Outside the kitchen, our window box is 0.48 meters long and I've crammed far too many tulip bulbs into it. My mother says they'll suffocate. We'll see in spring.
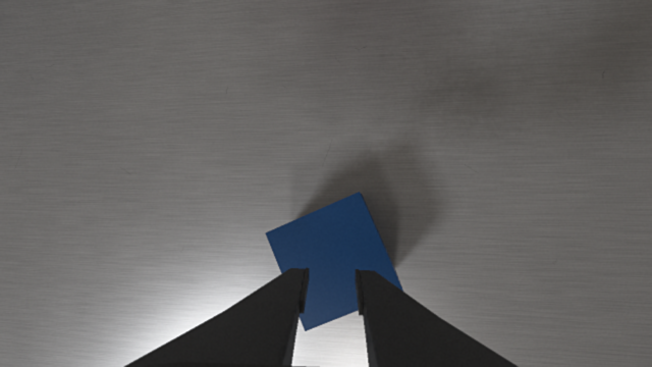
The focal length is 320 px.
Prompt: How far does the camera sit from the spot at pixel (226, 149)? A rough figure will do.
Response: ~0.2 meters.

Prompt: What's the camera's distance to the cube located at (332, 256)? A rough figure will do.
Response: ~0.14 meters.

